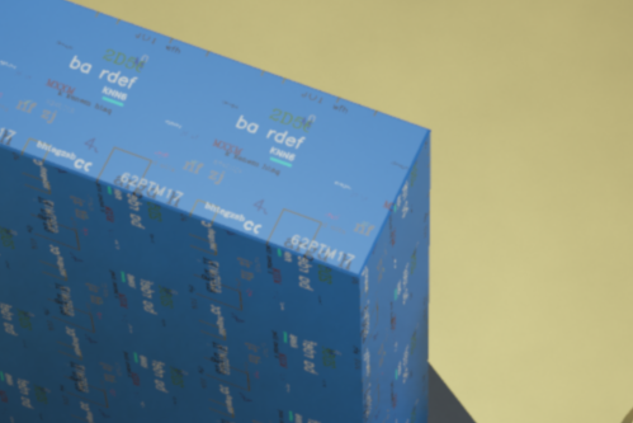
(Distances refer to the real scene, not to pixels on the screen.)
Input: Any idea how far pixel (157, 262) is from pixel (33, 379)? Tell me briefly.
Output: The Euclidean distance from pixel (157, 262) to pixel (33, 379) measures 13.8 cm.
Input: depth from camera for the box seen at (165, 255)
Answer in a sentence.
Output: The distance between the lens and the box seen at (165, 255) is 104.6 cm.
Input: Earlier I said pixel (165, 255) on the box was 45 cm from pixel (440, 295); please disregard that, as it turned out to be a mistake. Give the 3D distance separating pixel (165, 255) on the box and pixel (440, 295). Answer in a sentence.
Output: Going straight from pixel (165, 255) on the box to pixel (440, 295) covers 22.1 cm.
